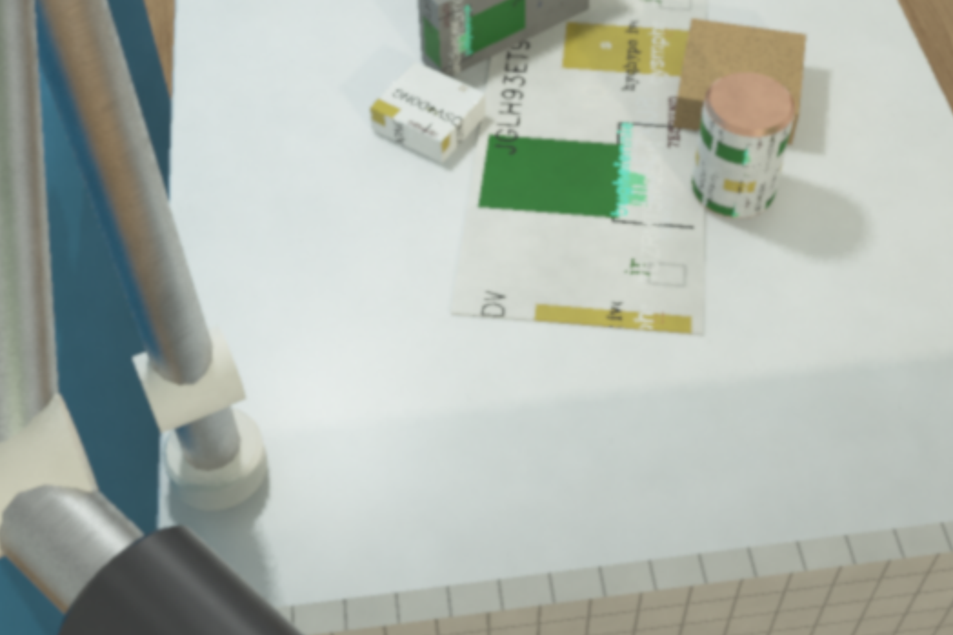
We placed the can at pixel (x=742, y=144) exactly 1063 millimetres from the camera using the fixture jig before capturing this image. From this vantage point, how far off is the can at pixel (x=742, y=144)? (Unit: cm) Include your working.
Distance = 106.3 cm (given)
So the depth is 106.3 cm.
